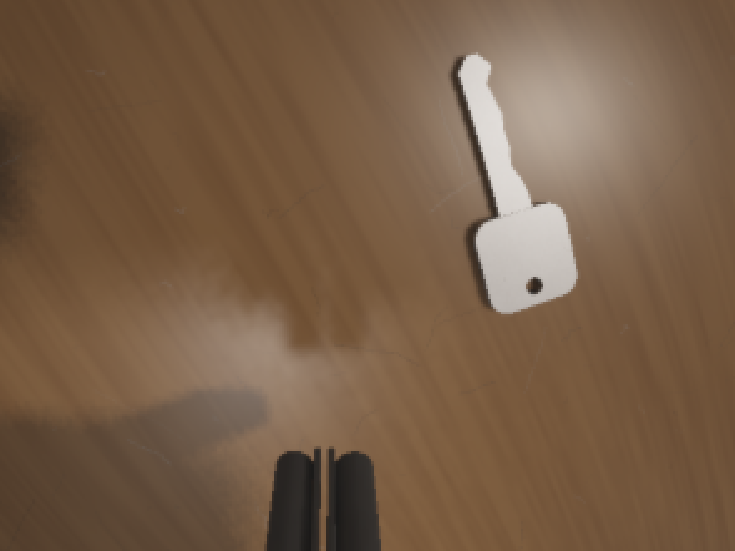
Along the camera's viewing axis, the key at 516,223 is 125 millimetres out.
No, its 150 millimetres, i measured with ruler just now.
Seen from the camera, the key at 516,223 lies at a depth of 150 millimetres.
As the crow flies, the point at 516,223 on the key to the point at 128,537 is 145 millimetres.
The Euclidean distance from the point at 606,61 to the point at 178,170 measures 113 millimetres.
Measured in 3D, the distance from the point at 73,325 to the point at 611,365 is 152 millimetres.
